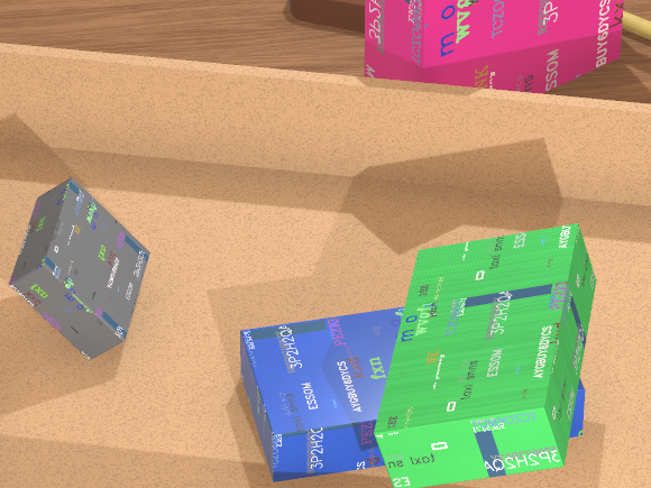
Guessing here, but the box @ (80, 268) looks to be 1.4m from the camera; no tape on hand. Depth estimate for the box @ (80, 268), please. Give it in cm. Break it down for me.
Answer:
Real span: about 8.2 cm
Opposite edges: (30, 221), (130, 317)
Apparent span = sqrt((130 - 30)^2 + (317 - 221)^2) = 139 px
Focal length: about 3780 px
Distance = focal length * real span / apparent span = 3780 * 8.2 / 139 = 223.0 cm
